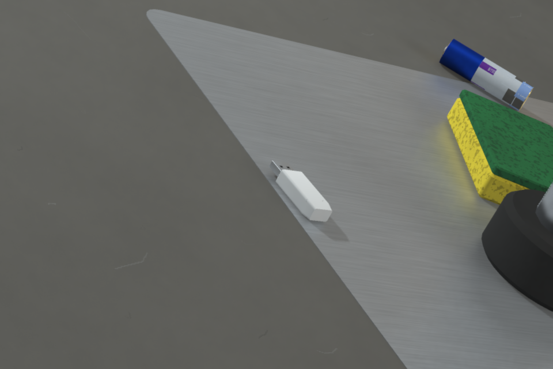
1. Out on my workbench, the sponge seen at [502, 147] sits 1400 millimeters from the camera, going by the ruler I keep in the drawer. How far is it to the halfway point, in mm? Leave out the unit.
700
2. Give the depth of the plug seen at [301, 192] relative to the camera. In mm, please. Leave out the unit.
1196
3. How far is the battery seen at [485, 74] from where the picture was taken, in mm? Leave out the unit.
1583
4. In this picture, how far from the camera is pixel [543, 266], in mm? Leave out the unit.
1238
